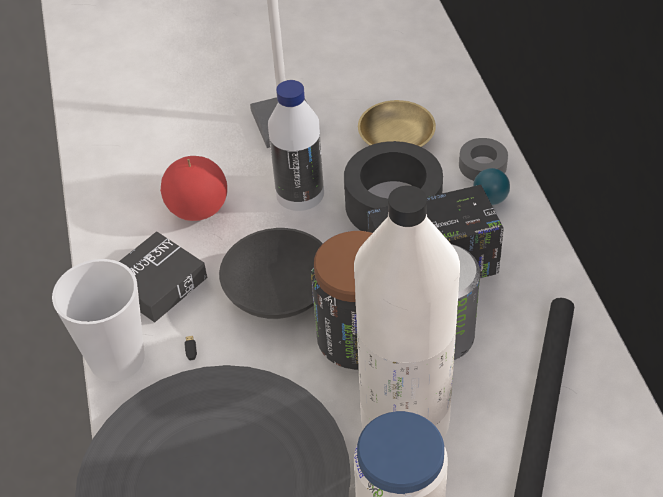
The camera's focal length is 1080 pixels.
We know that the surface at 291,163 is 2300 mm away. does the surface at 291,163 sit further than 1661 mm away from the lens yes
